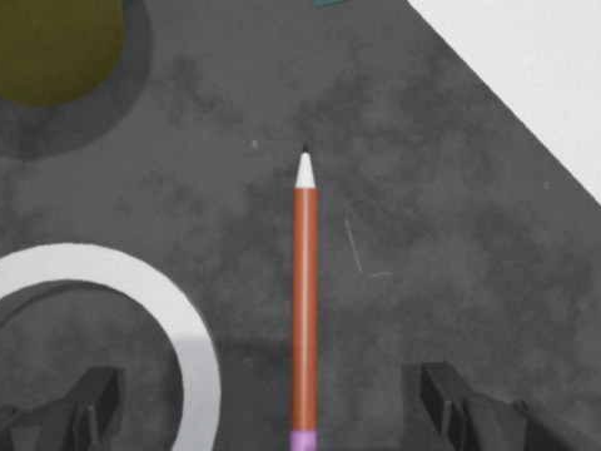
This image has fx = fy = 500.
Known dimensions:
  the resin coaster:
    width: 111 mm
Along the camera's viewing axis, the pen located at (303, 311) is 182 mm out.
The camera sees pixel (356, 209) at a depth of 200 mm.
